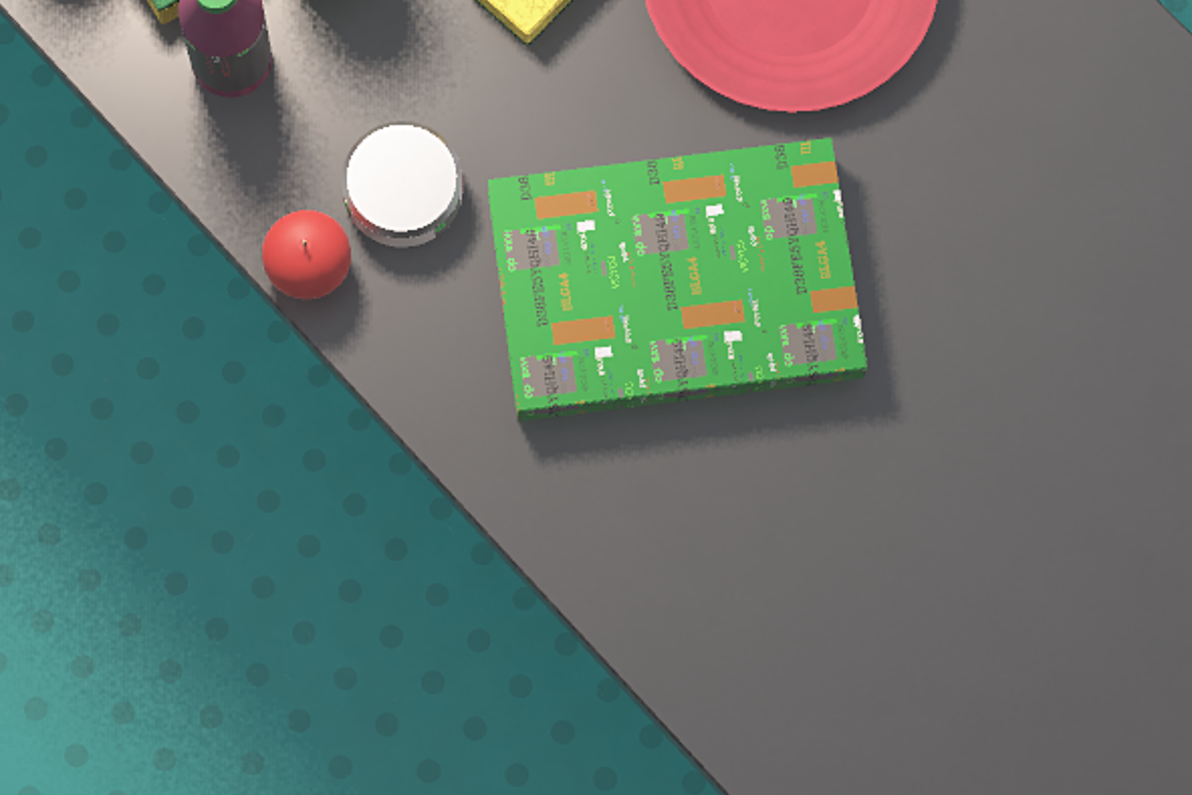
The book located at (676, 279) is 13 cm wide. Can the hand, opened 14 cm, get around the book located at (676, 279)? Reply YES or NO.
YES

